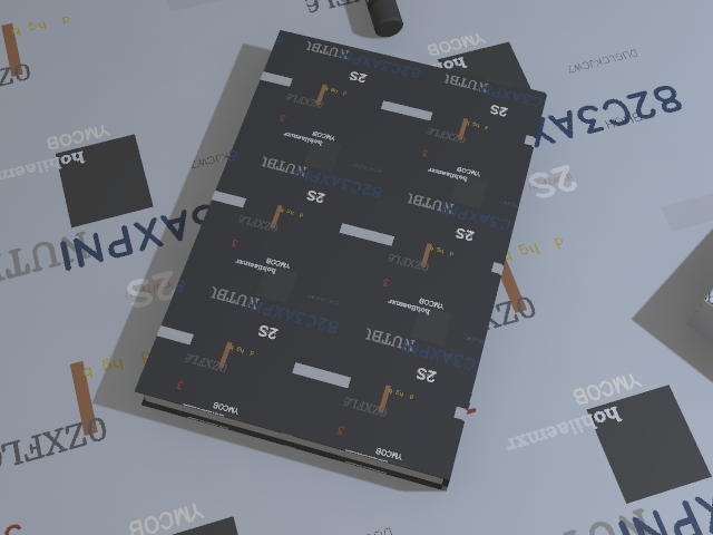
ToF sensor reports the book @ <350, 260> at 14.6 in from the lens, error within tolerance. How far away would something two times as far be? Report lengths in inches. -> Going by the figure you gave, it's 29.2 in.
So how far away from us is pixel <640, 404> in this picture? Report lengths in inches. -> 14.3 in from the camera.
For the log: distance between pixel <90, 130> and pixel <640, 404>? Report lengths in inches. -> Straight line: 8.9 in.
